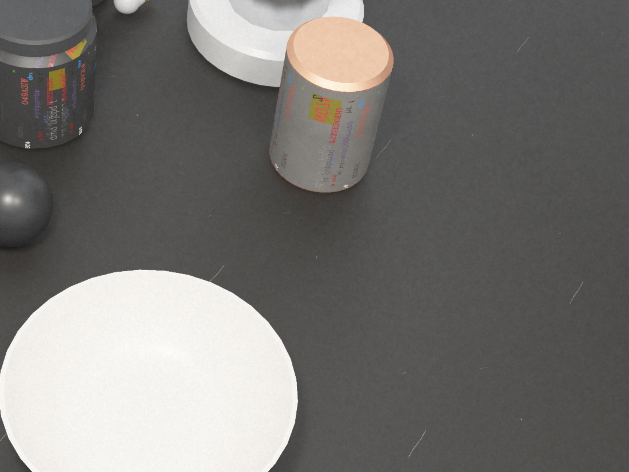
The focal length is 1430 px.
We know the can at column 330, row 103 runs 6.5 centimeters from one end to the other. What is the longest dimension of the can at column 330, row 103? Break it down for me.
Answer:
Actual size = 6.5 cm (given)
Answer: 6.5 cm
